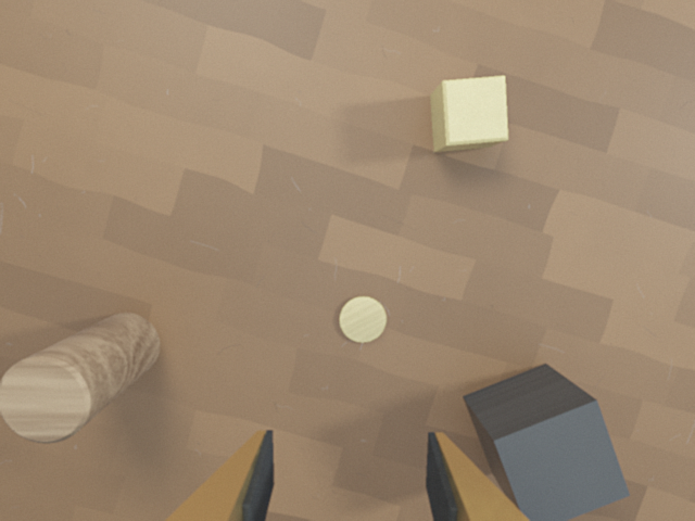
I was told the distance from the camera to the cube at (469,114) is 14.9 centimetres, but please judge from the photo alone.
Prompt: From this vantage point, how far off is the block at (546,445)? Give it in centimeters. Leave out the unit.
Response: 19.6

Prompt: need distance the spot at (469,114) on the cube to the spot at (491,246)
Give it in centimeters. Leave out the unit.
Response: 6.8

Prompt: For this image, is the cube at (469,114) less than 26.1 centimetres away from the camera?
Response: yes

